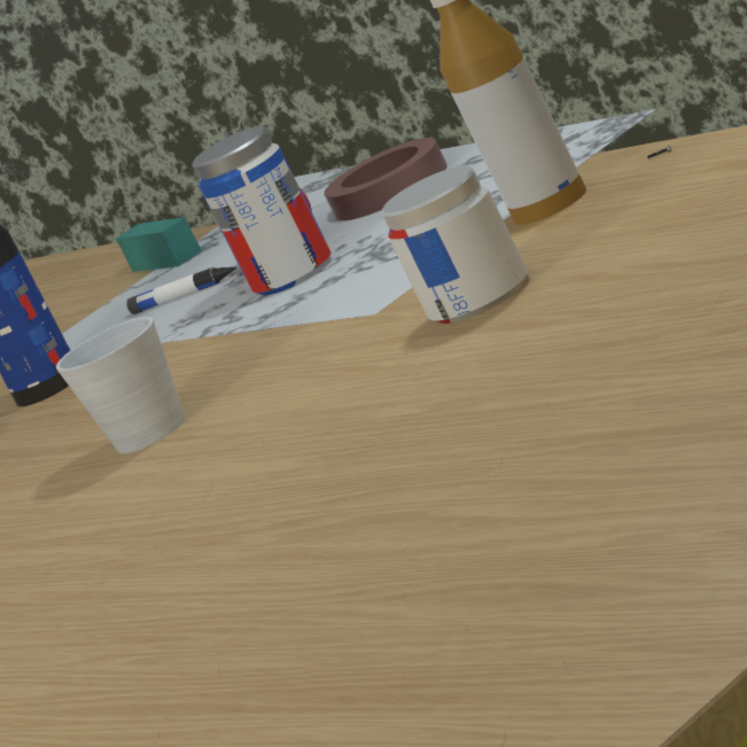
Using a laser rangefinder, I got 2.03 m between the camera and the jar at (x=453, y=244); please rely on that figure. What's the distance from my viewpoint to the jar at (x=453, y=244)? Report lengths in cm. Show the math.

Depth = 203.0 cm, as given
There's nothing to calculate: the depth is 203.0 cm.
